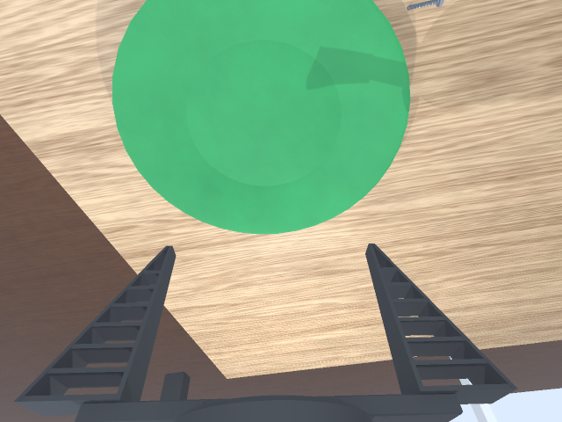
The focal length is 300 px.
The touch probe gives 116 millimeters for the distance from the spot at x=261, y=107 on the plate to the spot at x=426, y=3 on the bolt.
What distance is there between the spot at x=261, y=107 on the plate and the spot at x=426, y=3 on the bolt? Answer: 116 millimeters
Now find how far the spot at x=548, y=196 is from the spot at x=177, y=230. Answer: 361 millimeters
